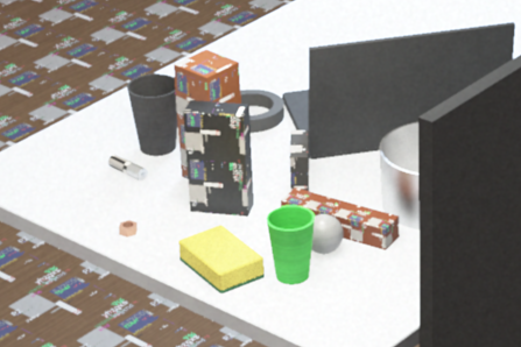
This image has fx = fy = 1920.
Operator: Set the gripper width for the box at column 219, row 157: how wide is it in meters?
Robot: 0.1
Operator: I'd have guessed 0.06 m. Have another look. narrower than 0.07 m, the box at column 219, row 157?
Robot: Nope.
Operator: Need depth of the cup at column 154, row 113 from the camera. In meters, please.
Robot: 2.96
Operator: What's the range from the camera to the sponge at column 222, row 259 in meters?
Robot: 2.67
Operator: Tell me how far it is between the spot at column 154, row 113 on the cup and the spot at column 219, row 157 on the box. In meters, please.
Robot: 0.21
